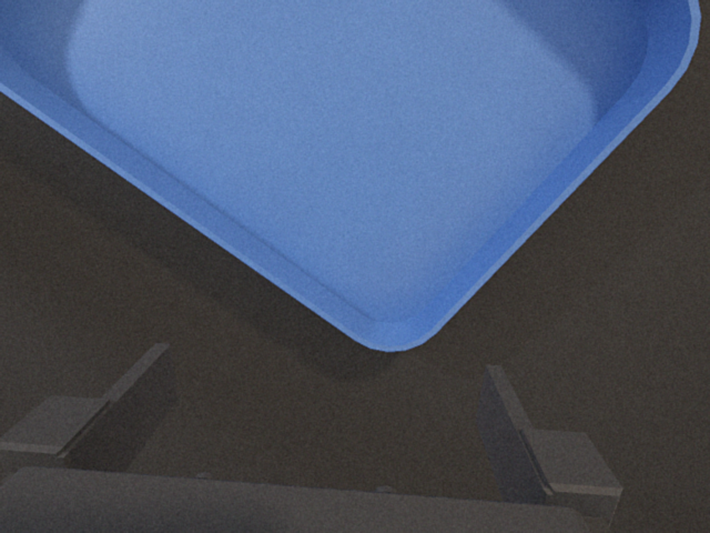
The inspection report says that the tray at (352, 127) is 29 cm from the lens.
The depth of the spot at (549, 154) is 29 cm.
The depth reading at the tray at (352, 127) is 29 cm.
